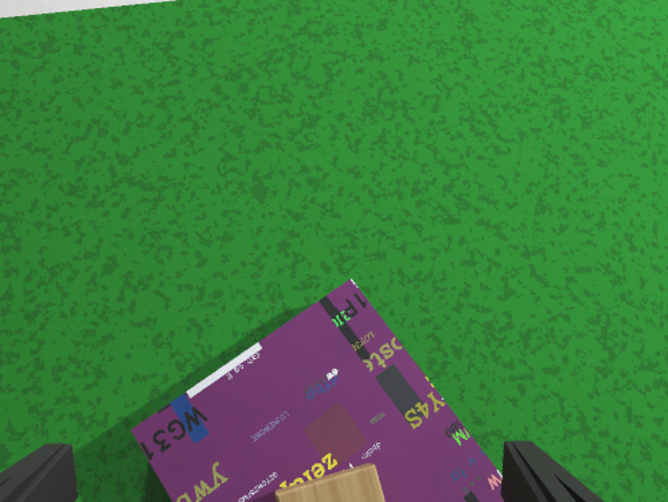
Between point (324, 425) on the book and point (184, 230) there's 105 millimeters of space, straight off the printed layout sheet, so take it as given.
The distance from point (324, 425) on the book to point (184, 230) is 105 millimeters.
